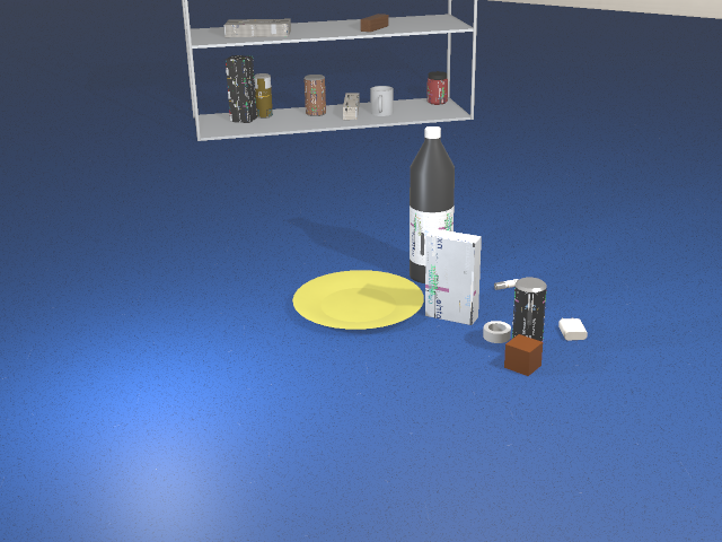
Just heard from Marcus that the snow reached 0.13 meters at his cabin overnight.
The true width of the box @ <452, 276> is 0.1 meters.
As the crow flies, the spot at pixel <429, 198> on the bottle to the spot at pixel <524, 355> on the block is 0.41 meters.
